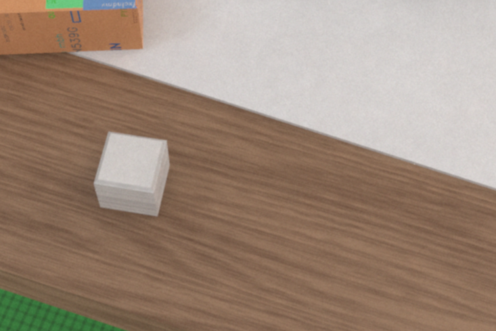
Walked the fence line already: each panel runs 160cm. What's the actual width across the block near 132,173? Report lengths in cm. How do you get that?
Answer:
Depth ≈ 30.6 cm
Endpoints: (98, 167), (165, 179)
Size in pixels = √((165 - 98)² + (179 - 167)²) = 68 px
Focal length ≈ 860 px
True size = depth × size in pixels / focal length = 30.6 × 68 / 860 = 2.4 cm
